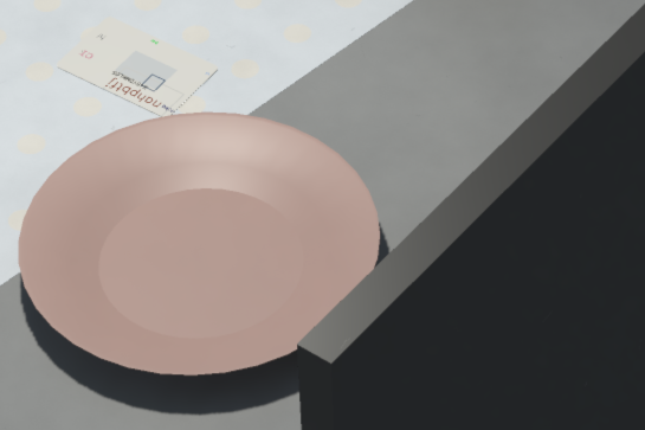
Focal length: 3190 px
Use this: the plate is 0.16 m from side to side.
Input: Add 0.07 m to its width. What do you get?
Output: 0.23 m
